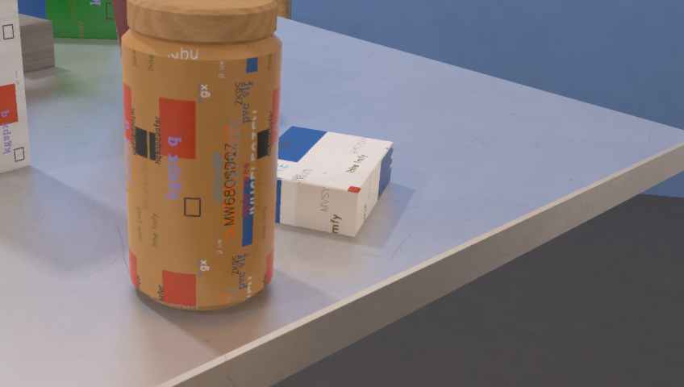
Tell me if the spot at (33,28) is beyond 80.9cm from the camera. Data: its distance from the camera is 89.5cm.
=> yes
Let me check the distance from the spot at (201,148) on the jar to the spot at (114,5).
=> It comes to 39.9cm.
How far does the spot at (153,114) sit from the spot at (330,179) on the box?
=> I get 18.2cm.
